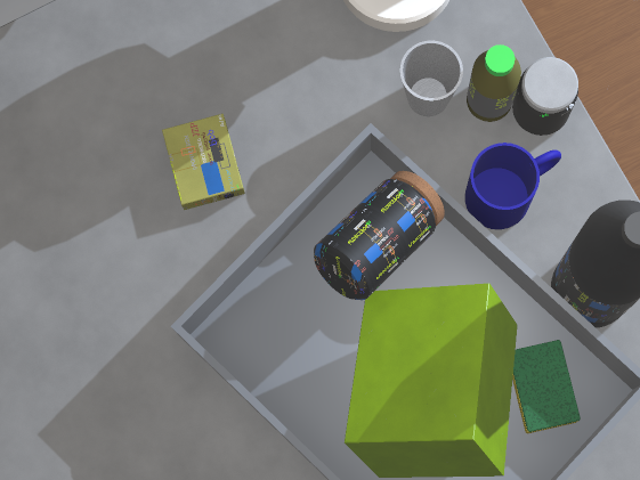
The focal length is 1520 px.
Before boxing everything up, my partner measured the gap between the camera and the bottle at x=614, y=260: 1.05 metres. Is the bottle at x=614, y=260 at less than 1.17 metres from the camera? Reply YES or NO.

YES

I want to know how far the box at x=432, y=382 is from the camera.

Approximately 1.12 metres

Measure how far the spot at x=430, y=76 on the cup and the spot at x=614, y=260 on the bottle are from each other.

Approximately 0.3 metres

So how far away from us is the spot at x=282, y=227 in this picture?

Approximately 1.22 metres

